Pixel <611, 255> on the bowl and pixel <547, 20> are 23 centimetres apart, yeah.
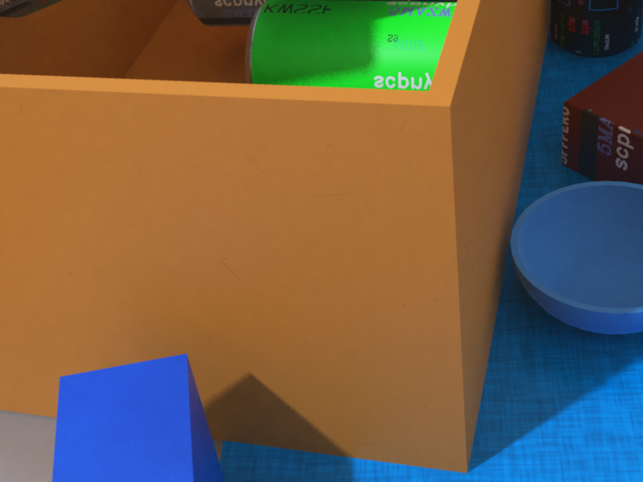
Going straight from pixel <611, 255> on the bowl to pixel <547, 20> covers 23 centimetres.
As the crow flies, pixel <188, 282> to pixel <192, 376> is 3.9 centimetres.
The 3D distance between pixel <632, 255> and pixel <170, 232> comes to 26 centimetres.
